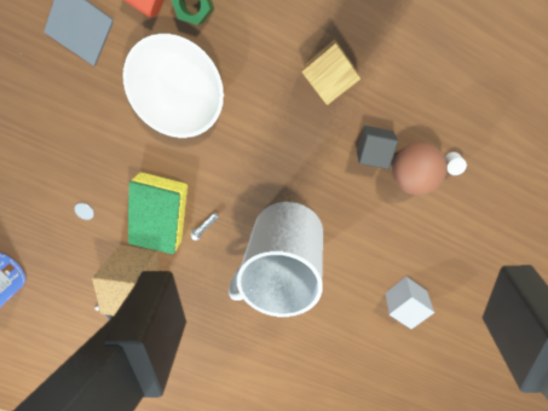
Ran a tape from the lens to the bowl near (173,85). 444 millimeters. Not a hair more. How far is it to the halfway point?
222 millimeters
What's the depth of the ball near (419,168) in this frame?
396 millimeters
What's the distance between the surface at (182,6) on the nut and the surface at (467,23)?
304 millimeters
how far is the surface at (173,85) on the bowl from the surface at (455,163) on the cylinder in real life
353 millimeters
